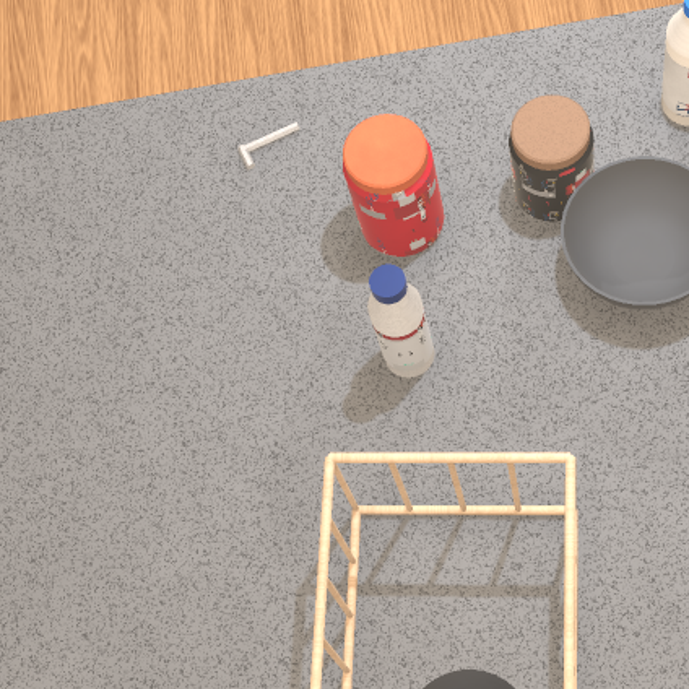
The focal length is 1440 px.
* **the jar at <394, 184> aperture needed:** 7 cm
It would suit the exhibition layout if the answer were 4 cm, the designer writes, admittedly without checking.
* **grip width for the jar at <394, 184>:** 7 cm
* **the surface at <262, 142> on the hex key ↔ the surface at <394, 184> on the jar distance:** 23 cm
